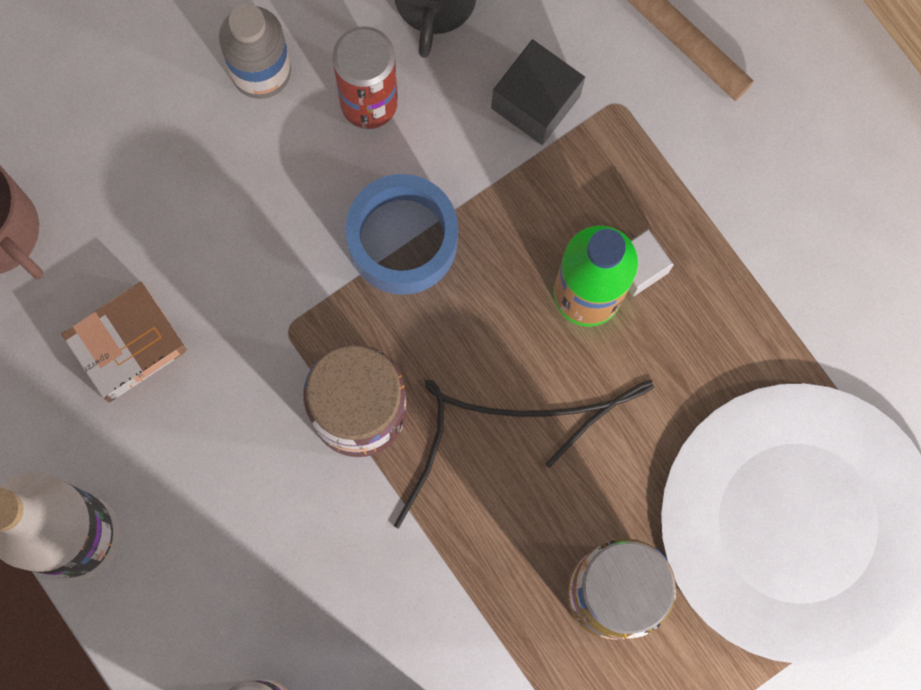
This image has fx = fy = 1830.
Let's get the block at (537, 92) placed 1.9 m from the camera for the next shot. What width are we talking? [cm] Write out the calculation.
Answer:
Distance ≈ 161.6 cm
Endpoints: (508, 70), (566, 113)
Size in pixels = sqrt((566 - 508)^2 + (113 - 70)^2) = 72 px
True size = distance * size in pixels / focal length = 161.6 * 72 / 1830 = 6.4 cm
